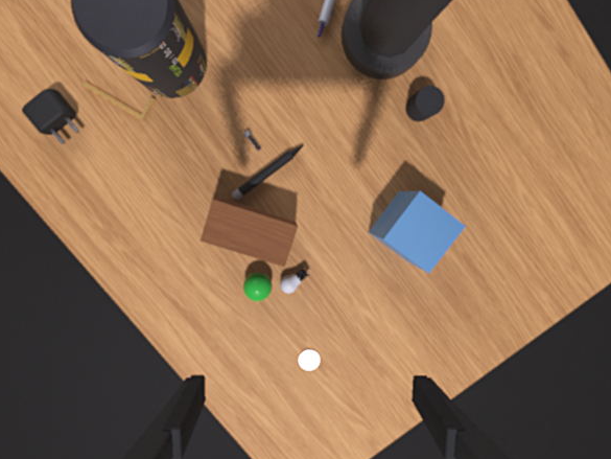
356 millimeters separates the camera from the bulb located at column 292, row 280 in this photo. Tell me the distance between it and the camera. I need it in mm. It's 356 millimeters, as stated.
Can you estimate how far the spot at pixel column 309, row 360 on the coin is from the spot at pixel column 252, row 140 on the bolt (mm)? It comes to 255 millimeters.
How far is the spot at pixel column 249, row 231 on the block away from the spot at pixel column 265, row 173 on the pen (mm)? Straight line: 74 millimeters.
